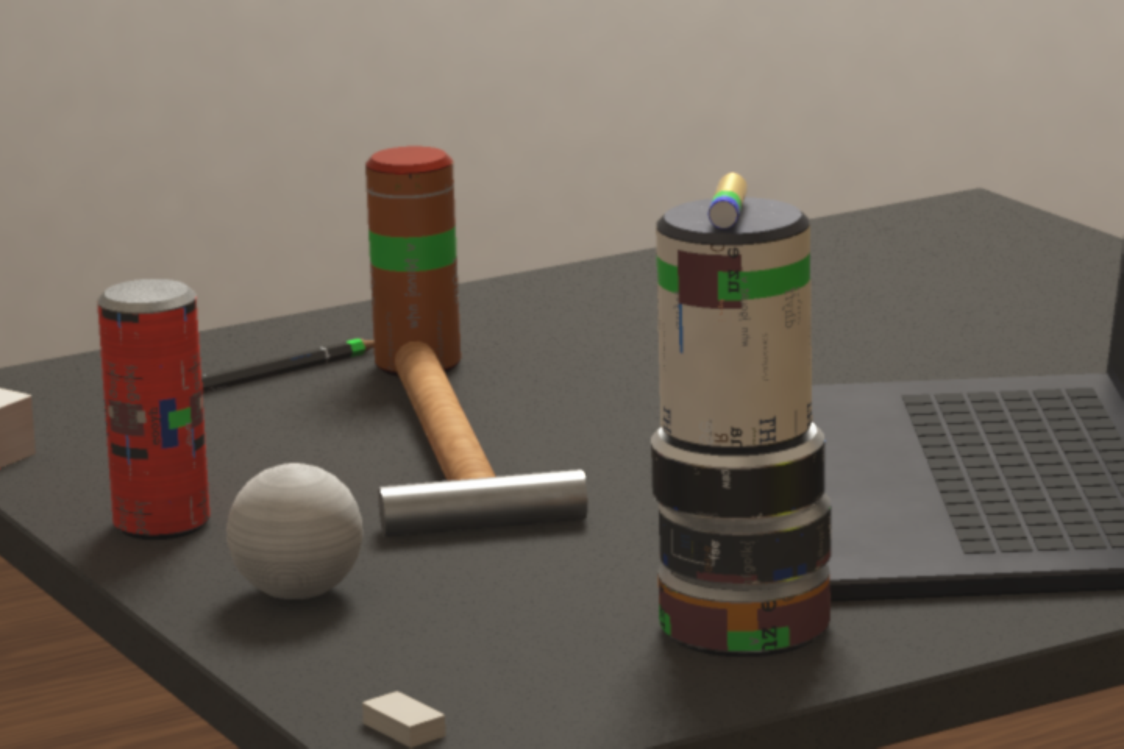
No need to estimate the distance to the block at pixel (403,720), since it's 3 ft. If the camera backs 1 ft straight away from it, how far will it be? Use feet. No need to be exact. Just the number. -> 4
